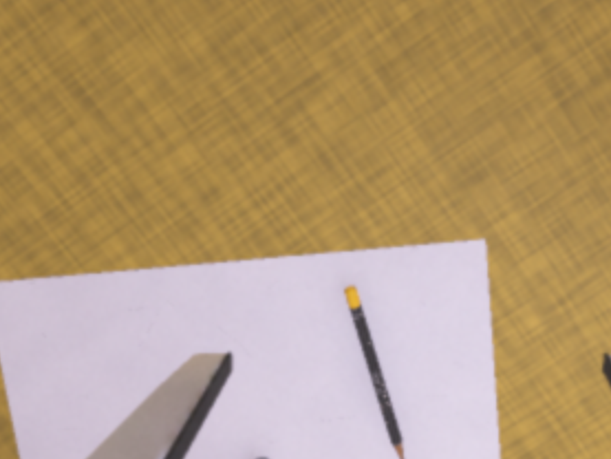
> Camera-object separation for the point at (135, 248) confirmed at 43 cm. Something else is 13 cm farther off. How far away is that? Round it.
56 cm.
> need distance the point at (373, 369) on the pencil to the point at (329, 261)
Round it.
About 7 cm.
